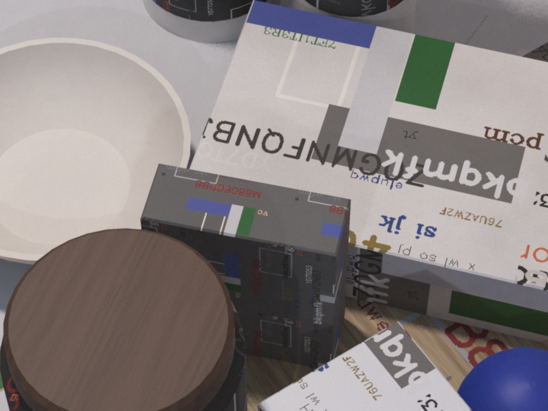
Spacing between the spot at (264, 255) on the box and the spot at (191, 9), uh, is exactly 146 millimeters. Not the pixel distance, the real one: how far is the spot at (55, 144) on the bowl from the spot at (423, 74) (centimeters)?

13.3 centimetres

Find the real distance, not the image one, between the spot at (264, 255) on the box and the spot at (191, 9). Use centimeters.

14.6 centimetres

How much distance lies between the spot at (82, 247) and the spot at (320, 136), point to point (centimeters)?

14 centimetres

